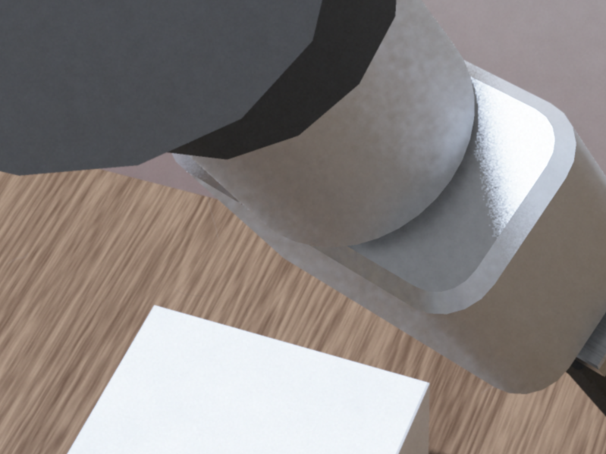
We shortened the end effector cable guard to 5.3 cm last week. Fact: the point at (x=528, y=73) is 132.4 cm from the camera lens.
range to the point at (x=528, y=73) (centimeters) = 132.4
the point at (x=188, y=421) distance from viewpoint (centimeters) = 91.1
